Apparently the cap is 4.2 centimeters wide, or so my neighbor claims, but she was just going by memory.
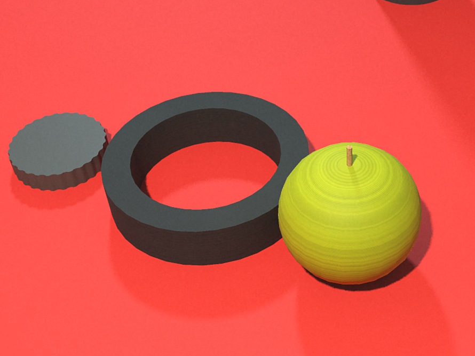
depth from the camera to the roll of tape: 45.9 centimeters
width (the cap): 5 centimeters
